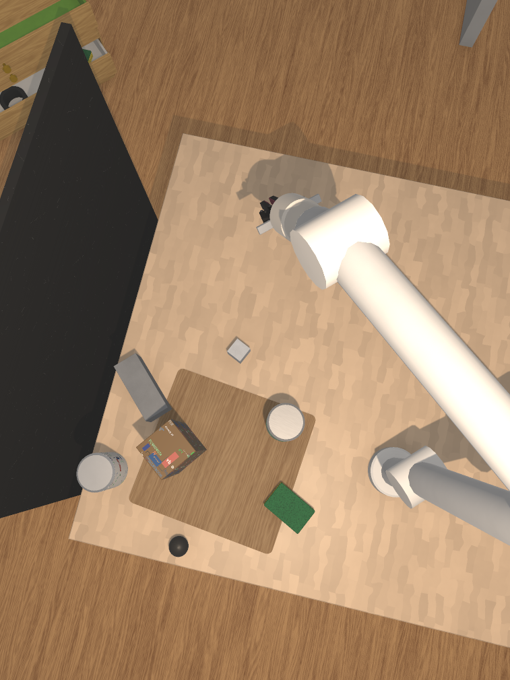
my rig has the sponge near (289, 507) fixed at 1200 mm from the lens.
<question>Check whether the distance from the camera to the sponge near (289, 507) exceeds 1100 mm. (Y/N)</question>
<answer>Y</answer>
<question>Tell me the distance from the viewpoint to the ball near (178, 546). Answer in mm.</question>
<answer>1173 mm</answer>
